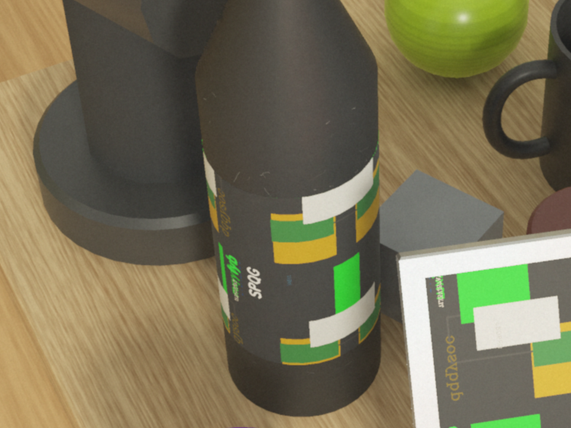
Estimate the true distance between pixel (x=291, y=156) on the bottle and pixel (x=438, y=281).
0.086 m.
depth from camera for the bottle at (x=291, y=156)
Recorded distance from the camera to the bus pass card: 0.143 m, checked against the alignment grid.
0.675 m.
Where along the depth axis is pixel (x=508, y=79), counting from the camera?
0.844 m.
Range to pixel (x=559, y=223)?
0.708 m.
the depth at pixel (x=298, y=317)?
0.748 m.
